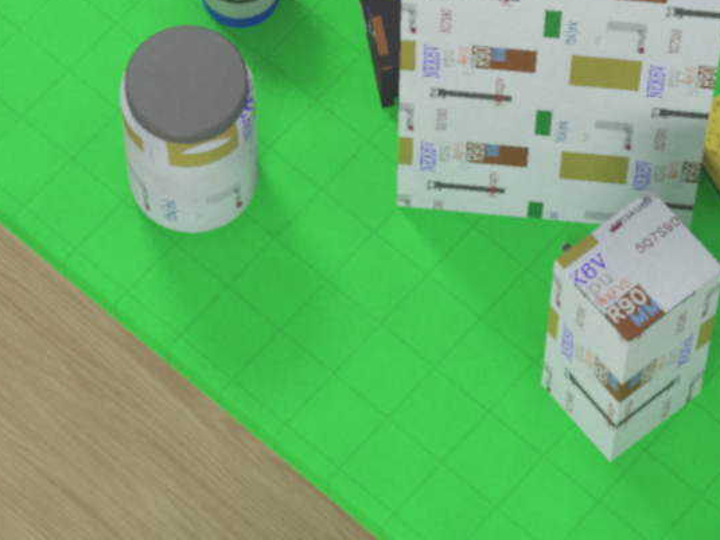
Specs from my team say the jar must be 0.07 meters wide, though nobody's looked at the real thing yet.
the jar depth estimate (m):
2.69
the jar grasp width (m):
0.08
